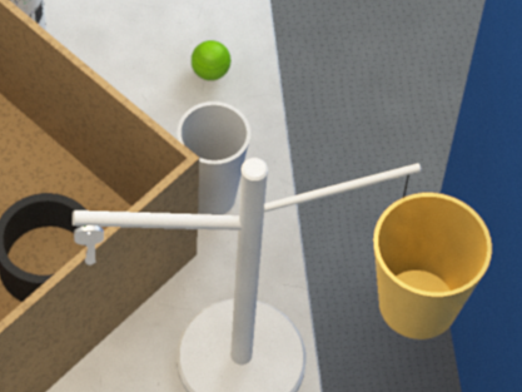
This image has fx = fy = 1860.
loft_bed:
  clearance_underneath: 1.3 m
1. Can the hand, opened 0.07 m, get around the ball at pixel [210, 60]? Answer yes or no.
Yes
